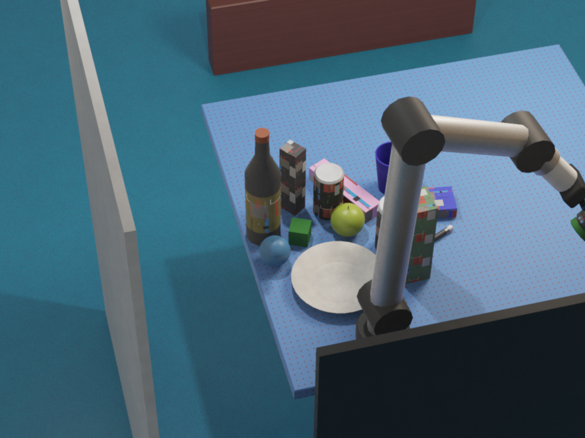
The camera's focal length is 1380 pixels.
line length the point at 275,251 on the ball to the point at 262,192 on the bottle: 13 cm
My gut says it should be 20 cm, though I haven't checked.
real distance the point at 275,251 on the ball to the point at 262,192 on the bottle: 13 cm
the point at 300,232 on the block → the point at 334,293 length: 16 cm
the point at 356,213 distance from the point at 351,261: 11 cm
